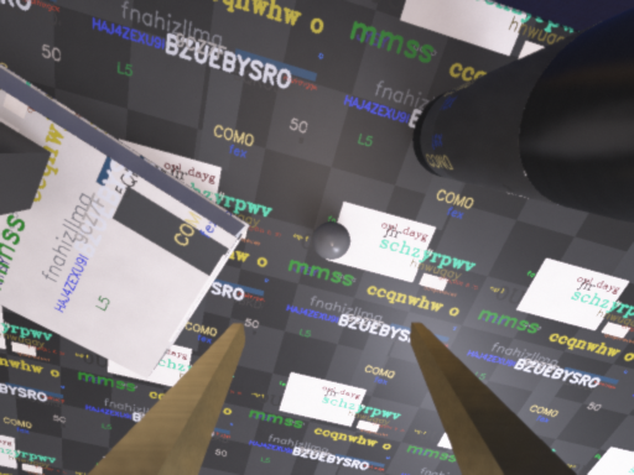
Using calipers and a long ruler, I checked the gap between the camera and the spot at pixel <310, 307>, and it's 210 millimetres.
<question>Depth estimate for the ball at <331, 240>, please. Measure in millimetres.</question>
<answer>167 millimetres</answer>
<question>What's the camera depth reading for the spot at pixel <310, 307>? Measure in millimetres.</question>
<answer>210 millimetres</answer>
